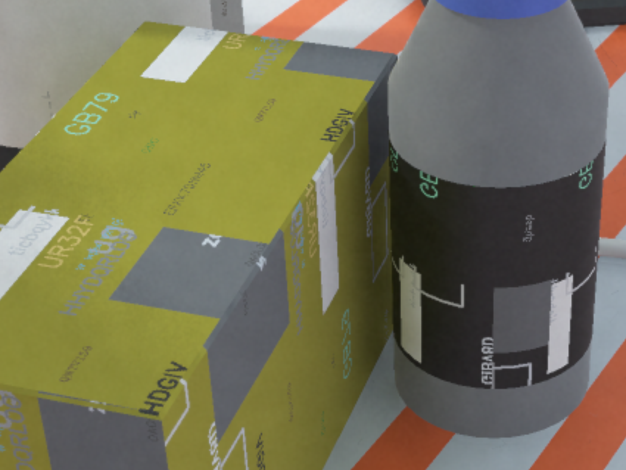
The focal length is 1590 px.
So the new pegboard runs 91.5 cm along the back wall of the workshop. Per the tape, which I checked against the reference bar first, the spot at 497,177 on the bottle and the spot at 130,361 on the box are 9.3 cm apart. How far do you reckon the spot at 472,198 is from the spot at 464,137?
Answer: 1.4 cm
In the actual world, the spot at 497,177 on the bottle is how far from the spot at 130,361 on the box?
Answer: 9.3 cm
